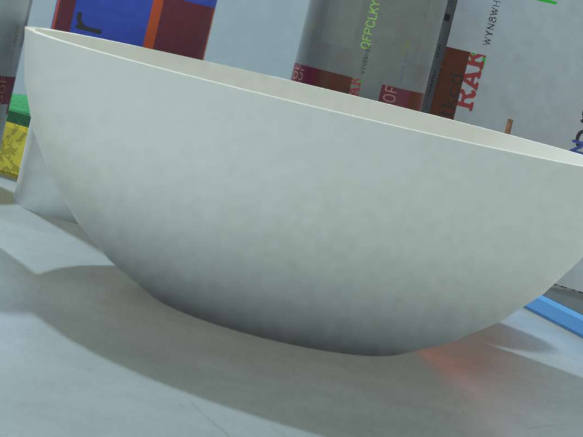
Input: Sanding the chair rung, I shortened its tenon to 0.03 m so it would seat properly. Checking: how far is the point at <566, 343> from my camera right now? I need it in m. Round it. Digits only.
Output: 0.62
